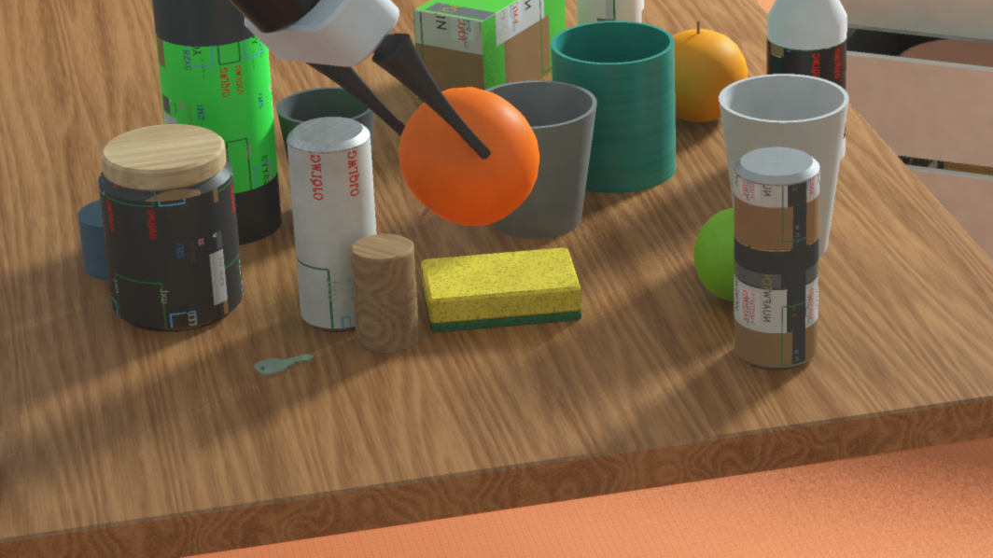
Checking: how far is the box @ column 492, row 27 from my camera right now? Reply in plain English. The box @ column 492, row 27 has a depth from the camera of 2.06m.
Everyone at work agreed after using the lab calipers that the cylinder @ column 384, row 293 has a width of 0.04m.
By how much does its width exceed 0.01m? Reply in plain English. It works out to 0.03m.
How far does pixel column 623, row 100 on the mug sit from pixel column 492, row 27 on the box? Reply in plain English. A straight line from pixel column 492, row 27 on the box to pixel column 623, row 100 on the mug would be 0.2m long.
